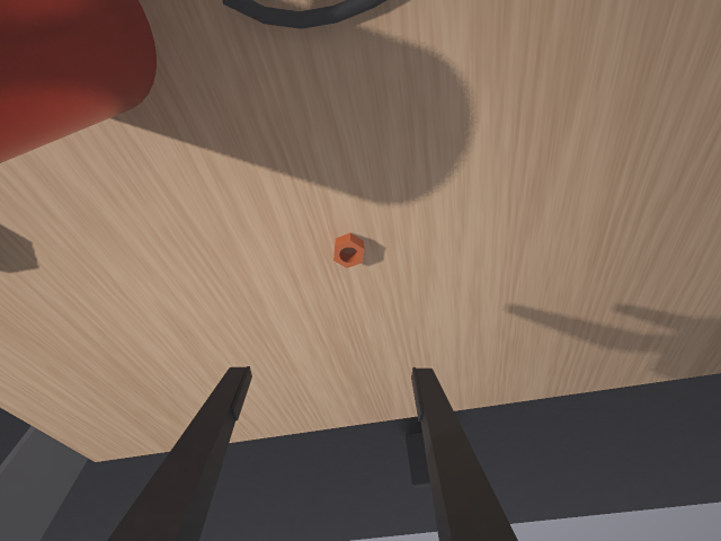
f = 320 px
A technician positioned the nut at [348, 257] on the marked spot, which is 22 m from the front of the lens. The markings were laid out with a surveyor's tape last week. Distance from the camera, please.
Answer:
About 22 cm, going by the photo. Is 22 m a typo?
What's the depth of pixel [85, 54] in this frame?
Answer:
10.9 cm
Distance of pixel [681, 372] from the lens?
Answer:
32.6 cm
